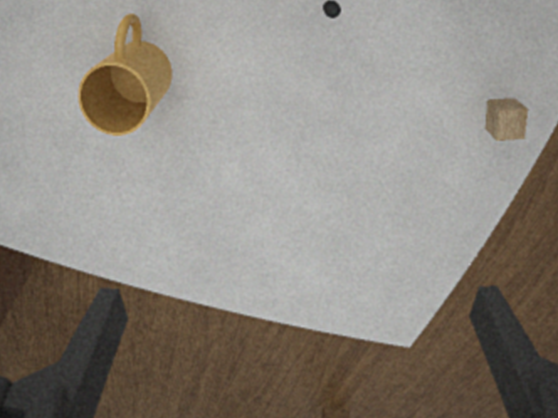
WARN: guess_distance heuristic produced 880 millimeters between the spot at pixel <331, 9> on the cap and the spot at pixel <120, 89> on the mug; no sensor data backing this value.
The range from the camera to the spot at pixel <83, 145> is 491 millimeters.
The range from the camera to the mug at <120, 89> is 450 millimeters.
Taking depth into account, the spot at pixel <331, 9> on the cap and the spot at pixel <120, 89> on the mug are 236 millimeters apart.
